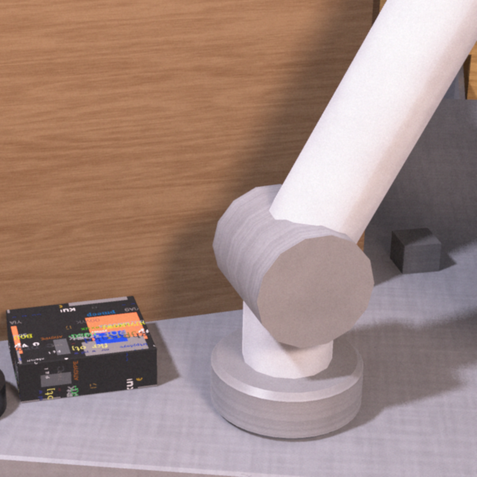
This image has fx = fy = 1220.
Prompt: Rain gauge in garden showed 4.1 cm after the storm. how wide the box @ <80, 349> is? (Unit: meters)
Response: 0.097 m

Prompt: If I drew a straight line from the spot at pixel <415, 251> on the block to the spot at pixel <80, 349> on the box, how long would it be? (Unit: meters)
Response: 0.309 m

